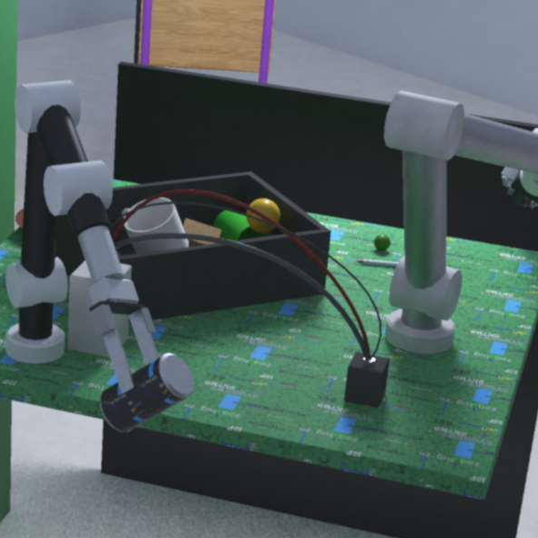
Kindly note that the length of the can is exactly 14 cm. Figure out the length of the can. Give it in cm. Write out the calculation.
Real span: about 14.0 cm (from the question)
No estimate is needed, so the answer is 14.0 cm.
